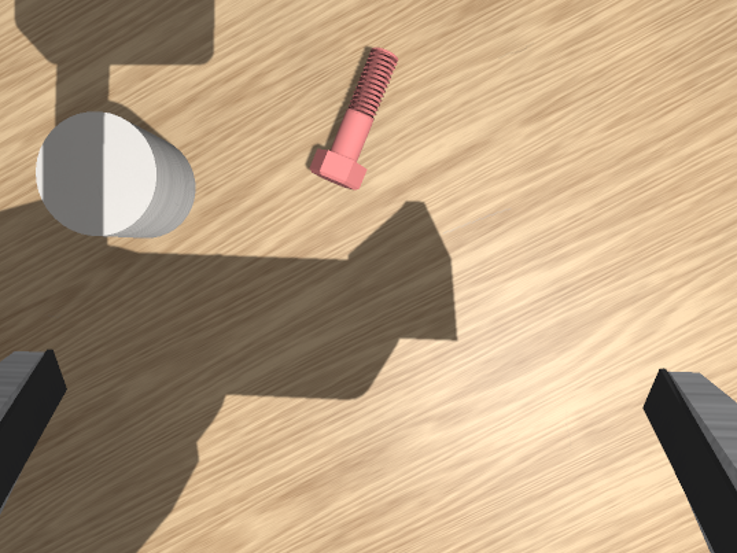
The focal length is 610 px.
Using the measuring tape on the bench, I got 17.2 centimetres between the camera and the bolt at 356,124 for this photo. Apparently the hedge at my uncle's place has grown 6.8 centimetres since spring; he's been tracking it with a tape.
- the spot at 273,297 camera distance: 18.5 centimetres
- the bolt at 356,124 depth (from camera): 17.2 centimetres
